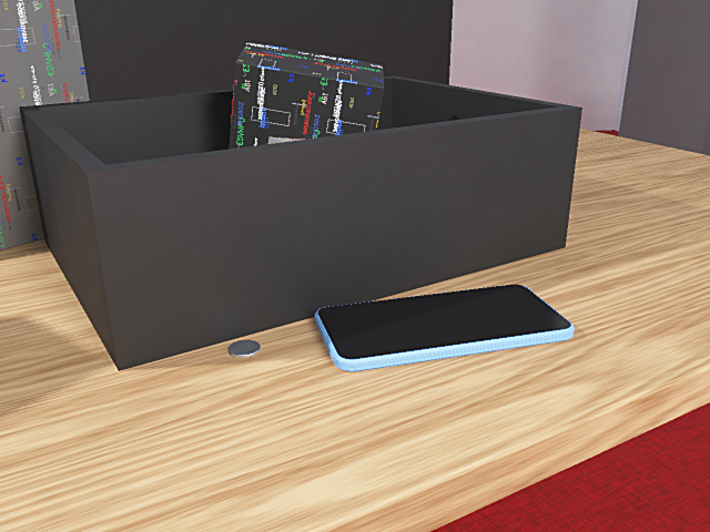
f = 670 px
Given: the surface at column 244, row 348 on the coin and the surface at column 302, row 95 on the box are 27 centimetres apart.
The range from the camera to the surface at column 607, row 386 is 44 centimetres.
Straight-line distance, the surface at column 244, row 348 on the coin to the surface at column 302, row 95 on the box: 27 centimetres.
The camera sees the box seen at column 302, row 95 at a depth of 64 centimetres.
